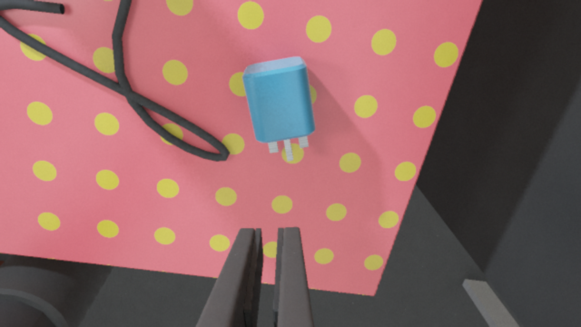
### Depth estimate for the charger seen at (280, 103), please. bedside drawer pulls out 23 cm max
22.4 cm

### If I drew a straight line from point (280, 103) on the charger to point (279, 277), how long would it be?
13.8 cm

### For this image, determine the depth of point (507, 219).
40.8 cm

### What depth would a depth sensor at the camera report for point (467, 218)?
47.9 cm

